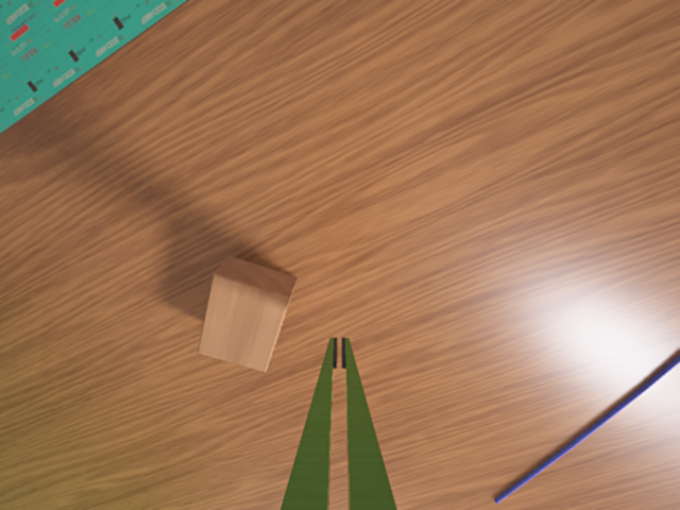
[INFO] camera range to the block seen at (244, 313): 15.7 centimeters
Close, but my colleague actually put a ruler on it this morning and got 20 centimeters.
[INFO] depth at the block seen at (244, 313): 20 centimeters
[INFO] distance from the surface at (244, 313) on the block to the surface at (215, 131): 12.4 centimeters
